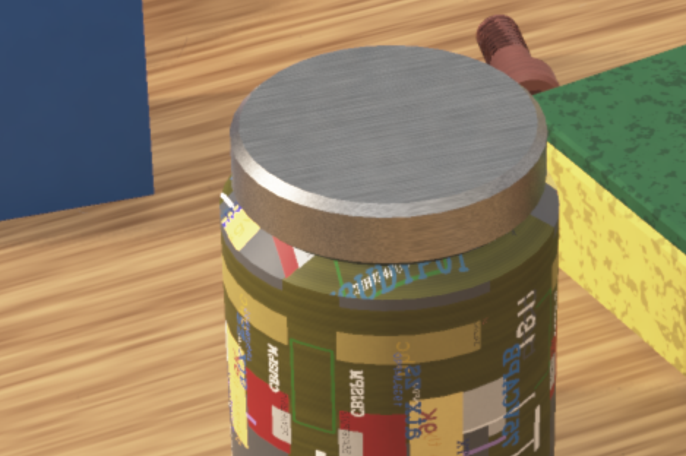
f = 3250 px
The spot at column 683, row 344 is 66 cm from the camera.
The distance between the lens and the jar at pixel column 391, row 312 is 57 cm.
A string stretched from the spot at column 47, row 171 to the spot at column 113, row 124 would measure 2 cm.
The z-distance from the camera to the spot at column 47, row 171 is 72 cm.
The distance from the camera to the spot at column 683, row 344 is 66 cm.
